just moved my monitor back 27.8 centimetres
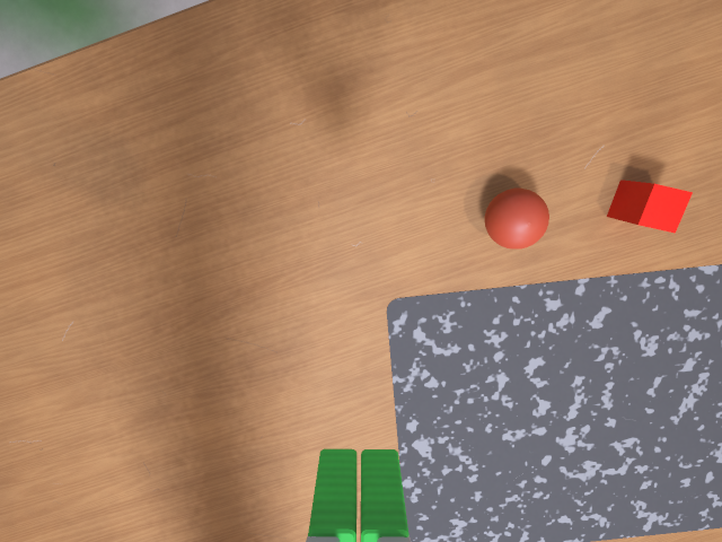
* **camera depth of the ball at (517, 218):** 25.2 centimetres.
